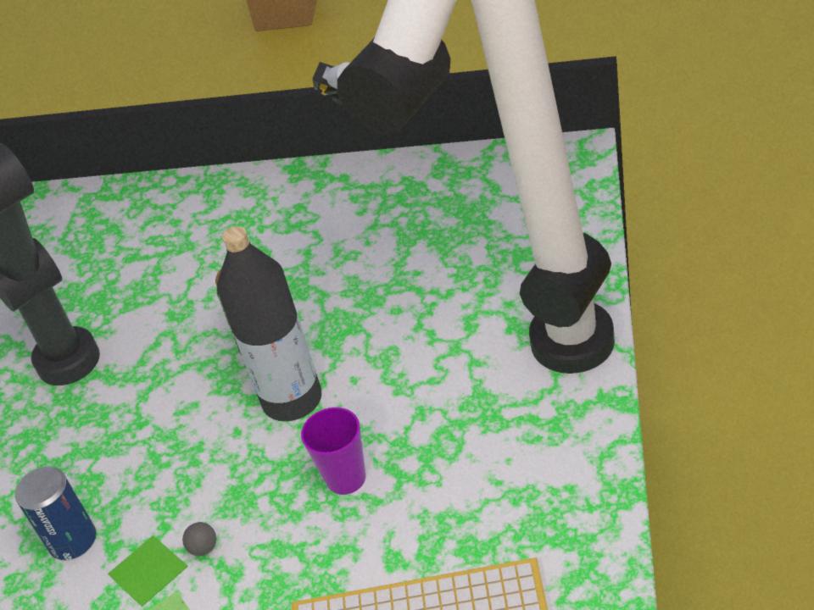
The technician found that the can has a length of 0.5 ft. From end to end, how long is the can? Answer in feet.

0.5 ft

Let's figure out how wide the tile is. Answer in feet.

Roughly 0.3 ft

